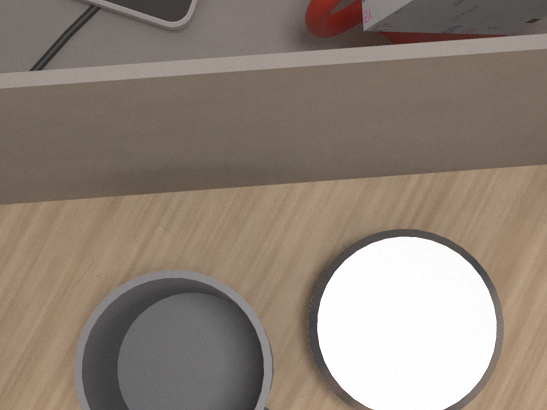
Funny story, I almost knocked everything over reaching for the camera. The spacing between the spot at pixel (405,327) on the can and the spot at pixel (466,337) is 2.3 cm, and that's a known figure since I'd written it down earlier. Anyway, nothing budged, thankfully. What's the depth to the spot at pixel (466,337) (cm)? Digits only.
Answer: 43.6
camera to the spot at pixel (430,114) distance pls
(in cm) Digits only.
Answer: 35.7
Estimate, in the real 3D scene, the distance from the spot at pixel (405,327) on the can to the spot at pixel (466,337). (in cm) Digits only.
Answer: 2.3
